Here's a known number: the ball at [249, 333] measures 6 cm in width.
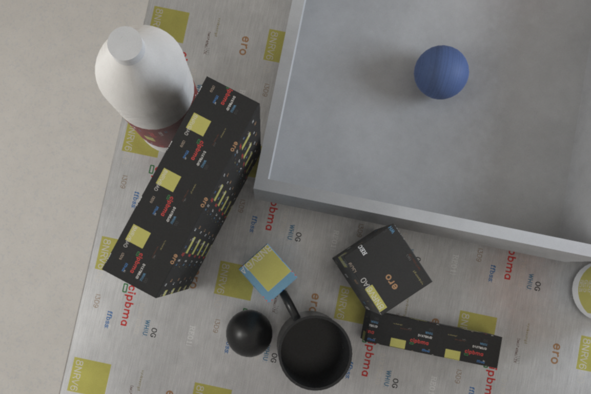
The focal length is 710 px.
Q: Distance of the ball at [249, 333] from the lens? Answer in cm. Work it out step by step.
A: True span ≈ 6.0 cm (as stated)
Edge pixels: (226, 333), (272, 333)
Span in pixels = 272 - 226 = 46 px
Distance from the camera = focal length × true span / span in pixels = 710 × 6.0 / 46 = 92.6 cm
